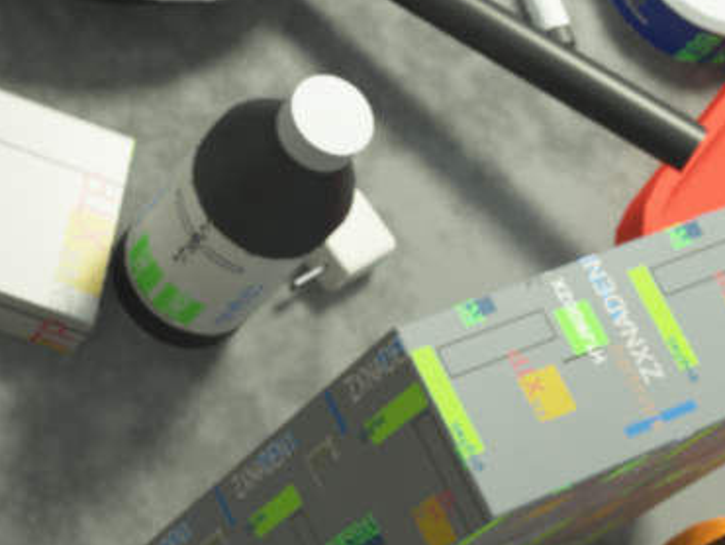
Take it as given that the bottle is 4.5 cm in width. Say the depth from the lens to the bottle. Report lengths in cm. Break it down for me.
Actual size = 4.5 cm, as given
Edge pixels: (190, 151), (302, 263)
Size in pixels = √((302 − 190)² + (263 − 151)²) = 158 px
Focal length ≈ 2350 px
Depth = focal length × actual size ÷ size in pixels = 2350 × 4.5 ÷ 158 = 66.9 cm
